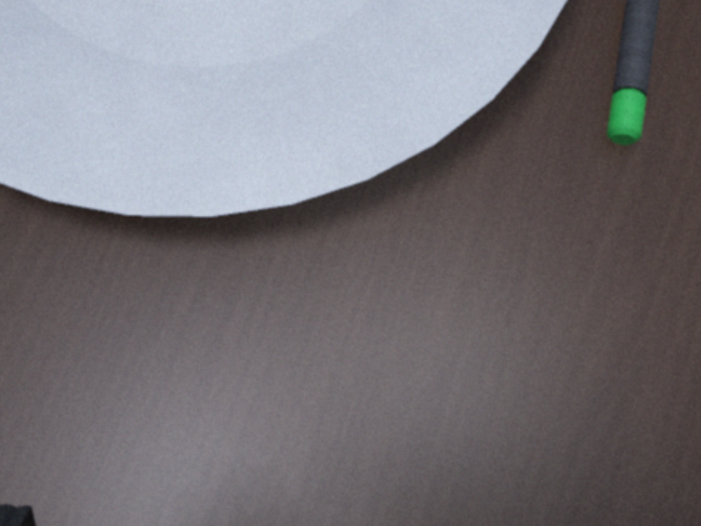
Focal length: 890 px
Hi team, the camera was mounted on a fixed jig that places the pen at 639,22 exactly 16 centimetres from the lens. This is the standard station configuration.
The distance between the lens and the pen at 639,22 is 16 centimetres.
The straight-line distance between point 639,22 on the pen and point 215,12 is 7.6 centimetres.
